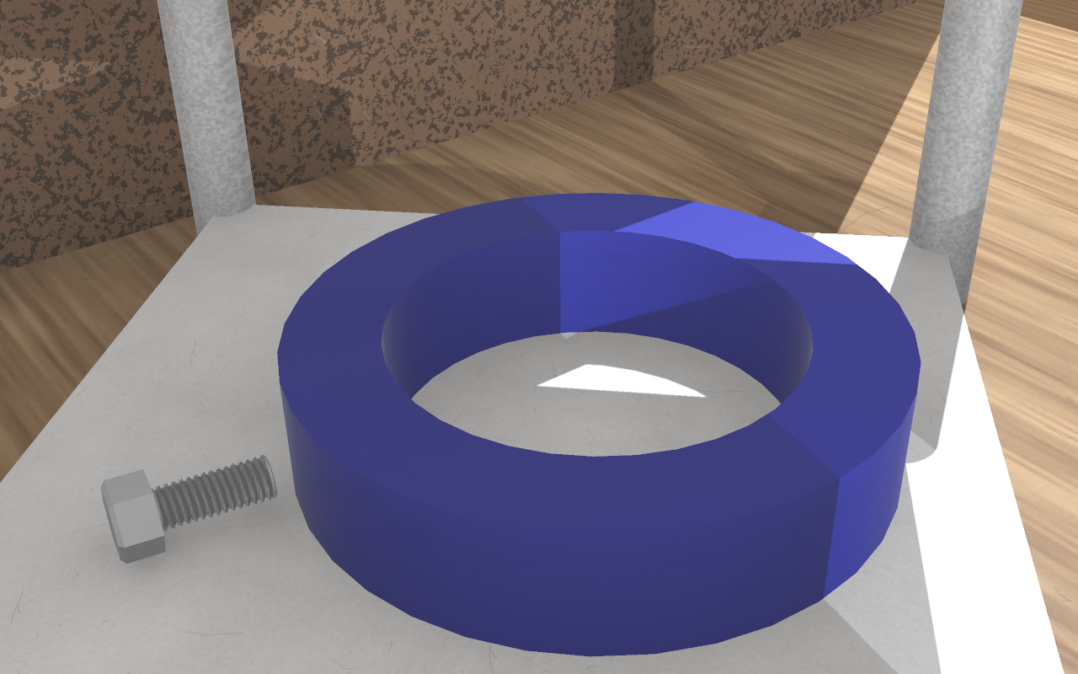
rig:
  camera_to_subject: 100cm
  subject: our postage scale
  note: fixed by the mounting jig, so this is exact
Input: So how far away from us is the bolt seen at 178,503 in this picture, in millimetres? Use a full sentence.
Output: Relative to the camera, the bolt seen at 178,503 sits at a depth of 213 millimetres.
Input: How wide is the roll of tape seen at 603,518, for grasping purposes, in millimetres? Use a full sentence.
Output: The width across the roll of tape seen at 603,518 works out to 101 millimetres.
